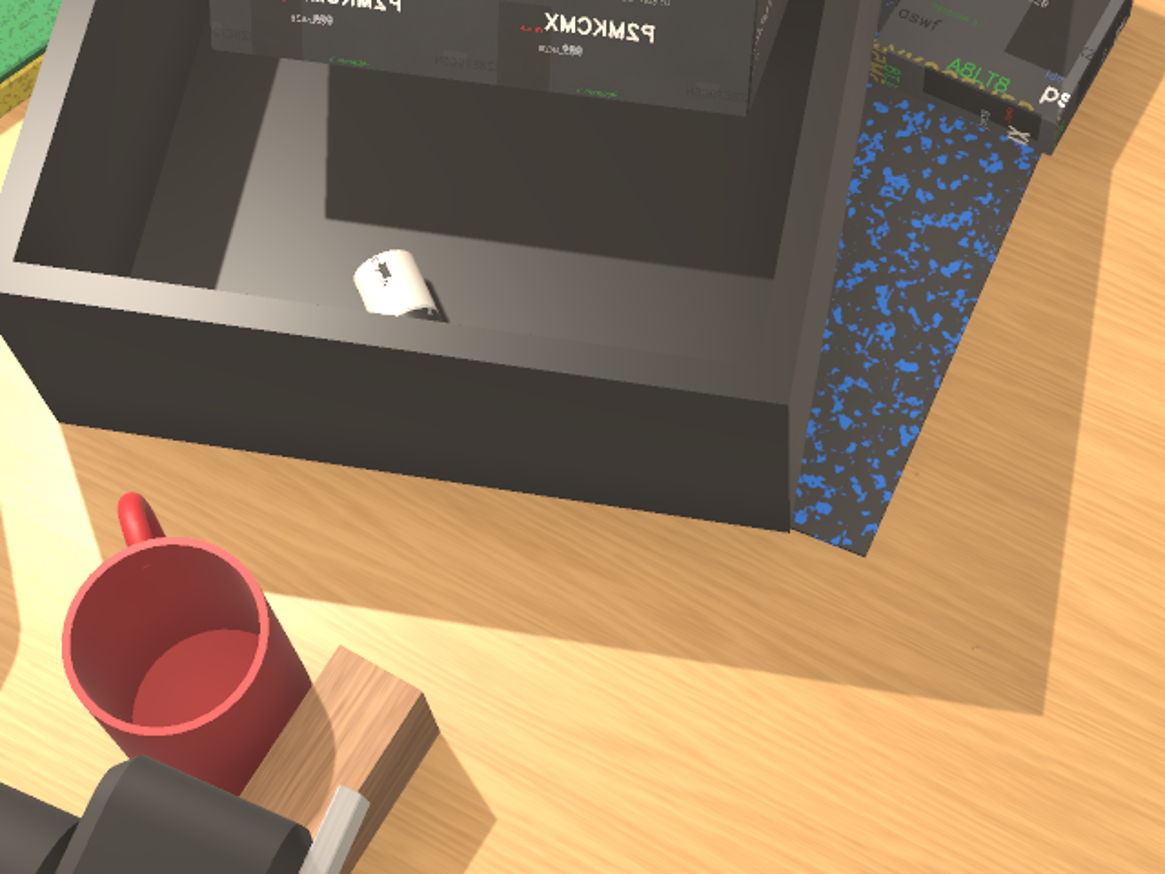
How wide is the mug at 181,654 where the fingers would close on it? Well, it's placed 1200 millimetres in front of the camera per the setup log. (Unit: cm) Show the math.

Depth = 120.0 cm (from the question)
Opposite edges: (79, 590), (285, 724)
Size in the image = √((285 − 79)² + (724 − 590)²) = 246 px
Focal length ≈ 2510 px
Physical size = depth × size in the image ÷ focal length = 120.0 × 246 ÷ 2510 = 11.8 cm
